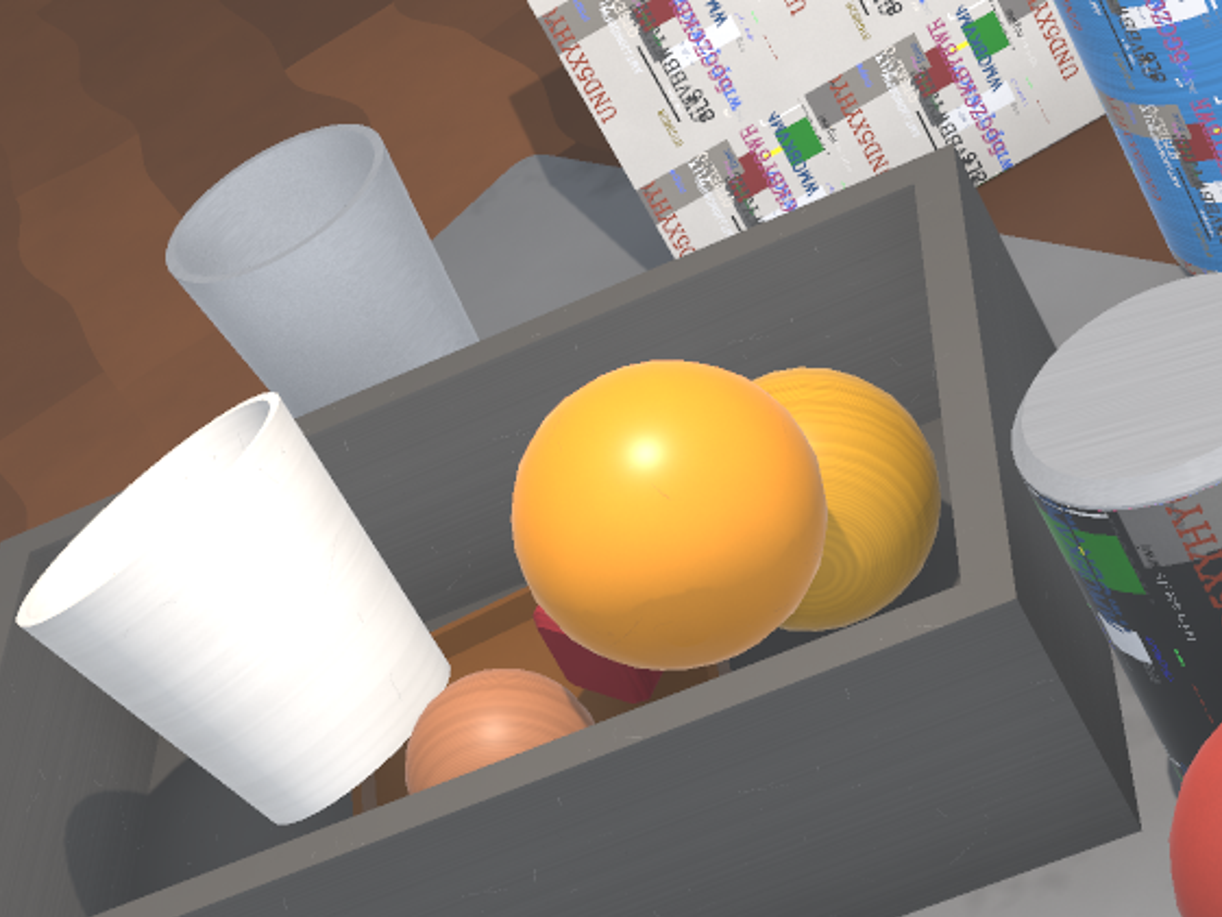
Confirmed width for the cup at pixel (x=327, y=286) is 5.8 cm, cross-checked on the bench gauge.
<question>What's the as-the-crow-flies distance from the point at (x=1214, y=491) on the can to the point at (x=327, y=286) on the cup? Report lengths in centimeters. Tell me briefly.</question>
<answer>Straight line: 30.2 cm.</answer>
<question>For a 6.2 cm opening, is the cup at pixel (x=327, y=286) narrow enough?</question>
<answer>yes</answer>
